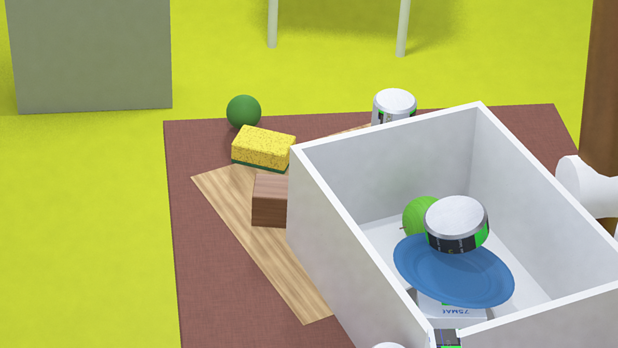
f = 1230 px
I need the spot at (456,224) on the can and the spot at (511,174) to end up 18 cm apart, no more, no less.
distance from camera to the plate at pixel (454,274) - 160 cm
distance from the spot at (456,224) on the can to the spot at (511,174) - 16 cm
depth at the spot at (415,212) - 172 cm
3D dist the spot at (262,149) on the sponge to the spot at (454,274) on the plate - 41 cm
